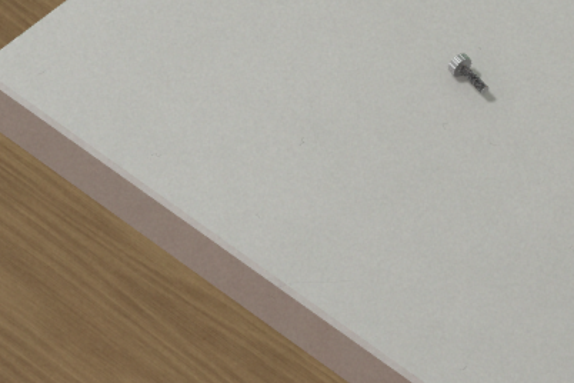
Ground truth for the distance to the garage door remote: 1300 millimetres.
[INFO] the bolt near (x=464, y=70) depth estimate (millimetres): 1247
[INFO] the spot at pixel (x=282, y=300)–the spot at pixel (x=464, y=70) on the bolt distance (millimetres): 133
